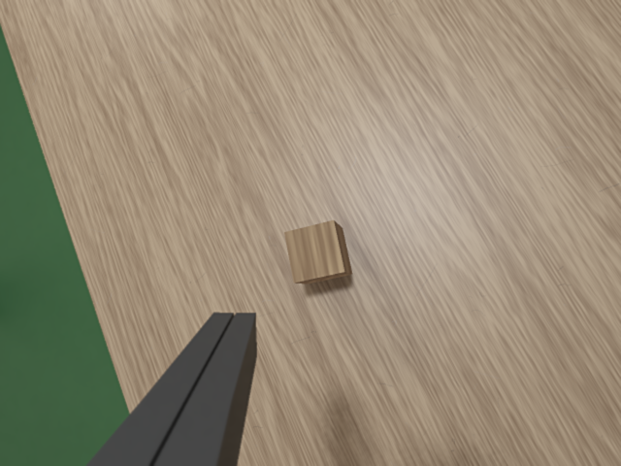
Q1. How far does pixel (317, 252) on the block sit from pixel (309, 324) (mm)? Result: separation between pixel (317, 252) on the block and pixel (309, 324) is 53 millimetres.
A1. 53 millimetres

